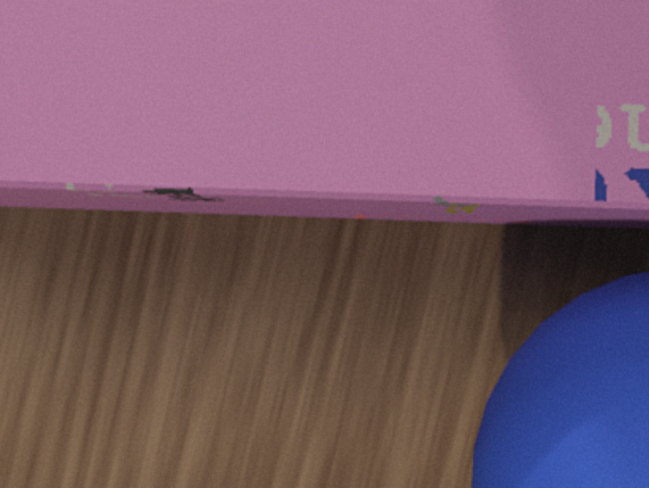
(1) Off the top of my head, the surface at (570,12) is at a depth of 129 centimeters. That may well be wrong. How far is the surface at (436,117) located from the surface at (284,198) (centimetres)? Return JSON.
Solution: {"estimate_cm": 2.2}
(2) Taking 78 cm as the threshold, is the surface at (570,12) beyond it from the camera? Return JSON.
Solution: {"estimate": false}
